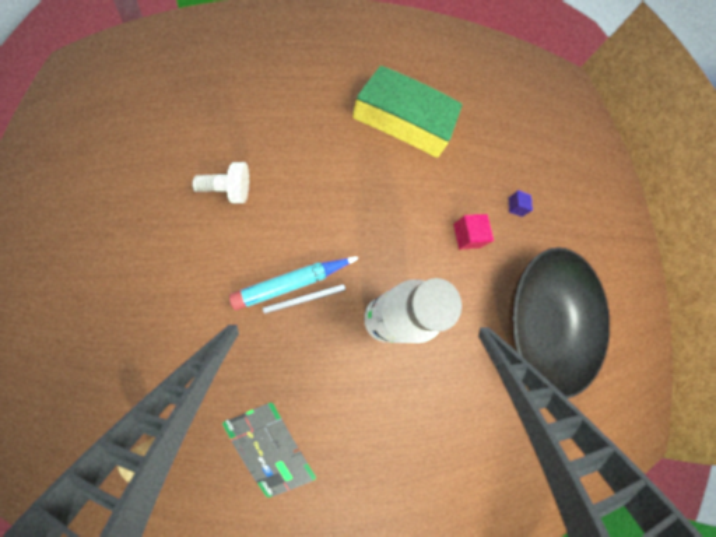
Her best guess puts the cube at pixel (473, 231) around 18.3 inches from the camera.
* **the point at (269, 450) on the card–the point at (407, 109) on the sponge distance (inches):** 14.4
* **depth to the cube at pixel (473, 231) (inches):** 11
